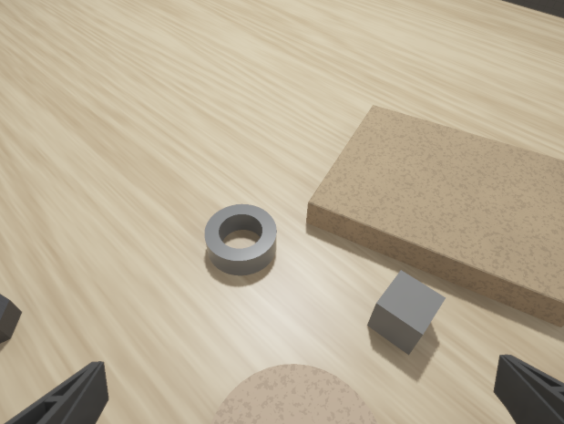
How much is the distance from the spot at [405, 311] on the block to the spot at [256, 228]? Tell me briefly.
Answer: Just about 4.9 in.
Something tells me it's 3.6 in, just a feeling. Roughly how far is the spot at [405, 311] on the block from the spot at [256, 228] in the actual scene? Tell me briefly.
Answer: Somewhere around 4.9 in.
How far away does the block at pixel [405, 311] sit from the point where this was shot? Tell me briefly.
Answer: Approximately 9.1 in.
